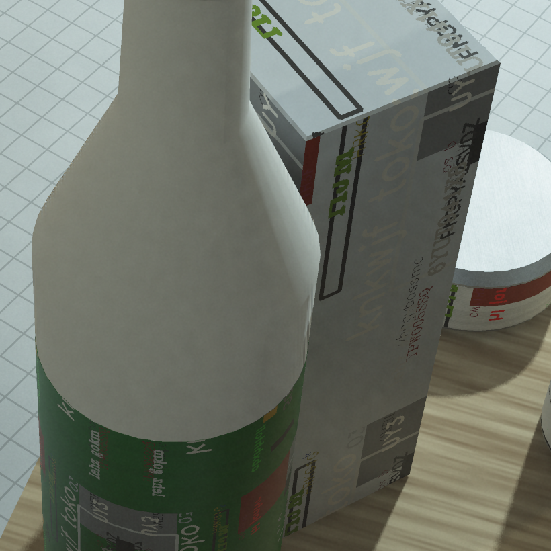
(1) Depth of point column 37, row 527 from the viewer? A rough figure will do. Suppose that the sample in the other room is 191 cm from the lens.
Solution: 64 cm
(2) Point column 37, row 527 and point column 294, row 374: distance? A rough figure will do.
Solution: 18 cm
